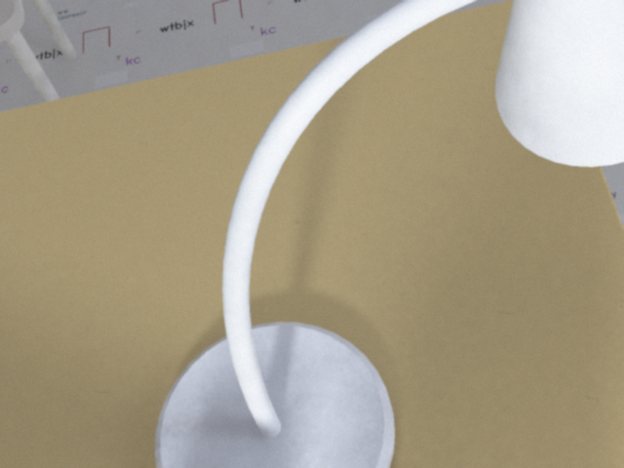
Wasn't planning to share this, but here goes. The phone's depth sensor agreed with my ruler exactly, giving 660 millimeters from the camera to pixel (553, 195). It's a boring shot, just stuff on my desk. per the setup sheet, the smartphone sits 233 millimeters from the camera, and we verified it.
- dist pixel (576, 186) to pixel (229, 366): 265 millimeters.
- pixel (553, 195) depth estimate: 660 millimeters.
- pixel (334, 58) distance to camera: 371 millimeters.
